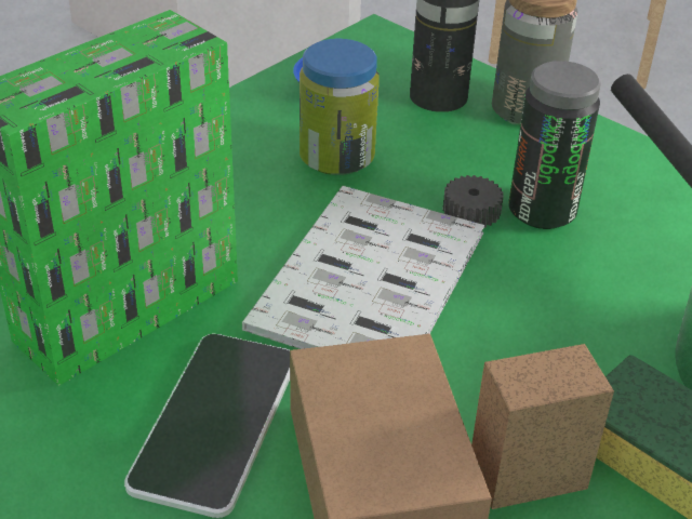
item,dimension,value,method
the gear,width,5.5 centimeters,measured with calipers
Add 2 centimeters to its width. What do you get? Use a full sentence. Going by the figure you gave, it's 7.5 centimeters.
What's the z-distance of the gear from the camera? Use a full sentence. In camera coordinates, the gear has a depth of 101.3 centimeters.
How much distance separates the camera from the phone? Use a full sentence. Measured from the camera, the phone is 81.2 centimeters away.
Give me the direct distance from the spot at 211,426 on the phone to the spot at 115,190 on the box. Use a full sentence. Going straight from the spot at 211,426 on the phone to the spot at 115,190 on the box covers 18.5 centimeters.
